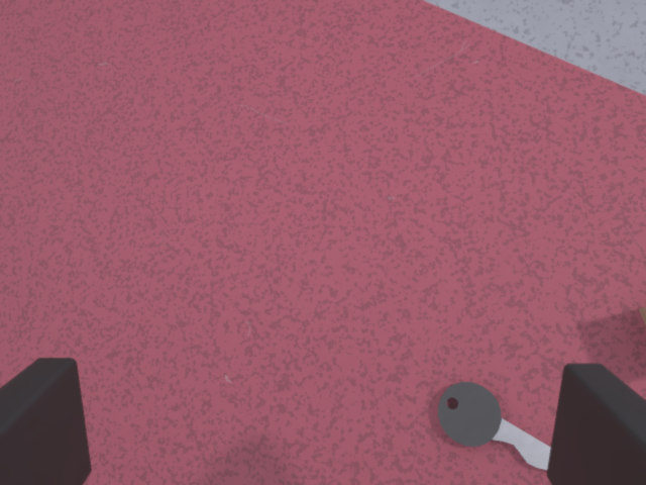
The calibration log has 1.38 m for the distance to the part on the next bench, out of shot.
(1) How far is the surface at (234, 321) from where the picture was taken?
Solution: It's roughly 0.19 m from the lens.
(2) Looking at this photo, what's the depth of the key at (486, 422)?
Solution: Roughly 0.16 m.
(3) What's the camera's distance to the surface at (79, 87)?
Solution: 0.25 m.
